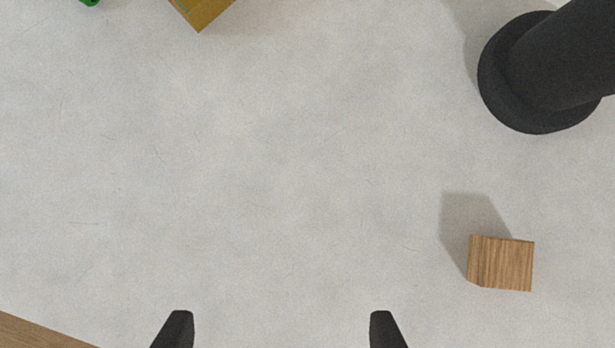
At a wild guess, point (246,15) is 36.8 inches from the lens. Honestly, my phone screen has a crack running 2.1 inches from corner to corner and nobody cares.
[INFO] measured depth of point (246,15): 14.9 inches
